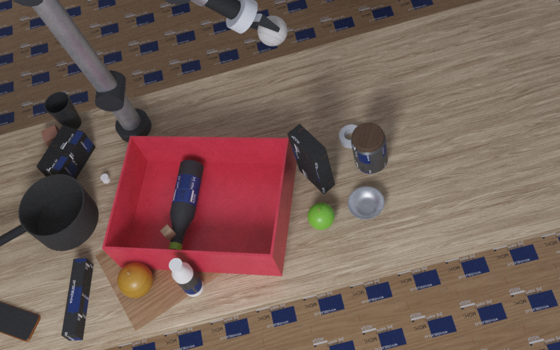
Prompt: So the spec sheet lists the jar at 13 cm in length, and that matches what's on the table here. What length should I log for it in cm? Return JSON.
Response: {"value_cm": 13}

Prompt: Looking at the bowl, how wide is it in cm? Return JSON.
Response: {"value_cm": 9}

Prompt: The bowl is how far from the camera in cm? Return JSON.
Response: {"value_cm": 178}

